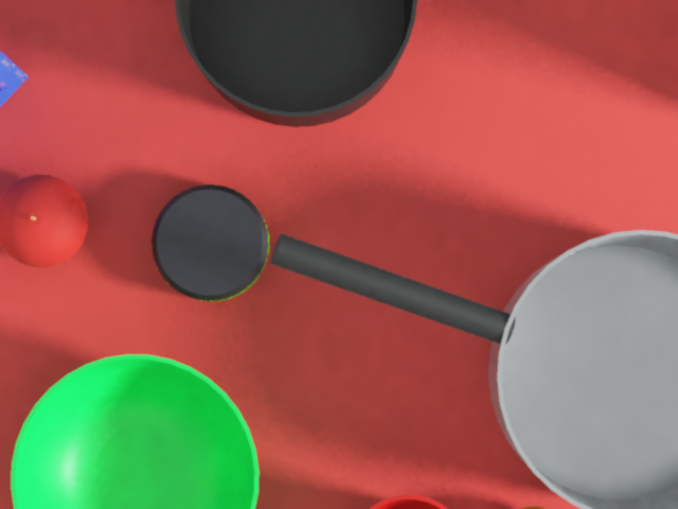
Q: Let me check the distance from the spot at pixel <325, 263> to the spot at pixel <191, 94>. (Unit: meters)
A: 0.2m.
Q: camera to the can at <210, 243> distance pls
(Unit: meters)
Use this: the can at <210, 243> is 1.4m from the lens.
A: 1.4m.
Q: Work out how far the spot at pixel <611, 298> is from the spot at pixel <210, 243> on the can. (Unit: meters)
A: 0.3m.
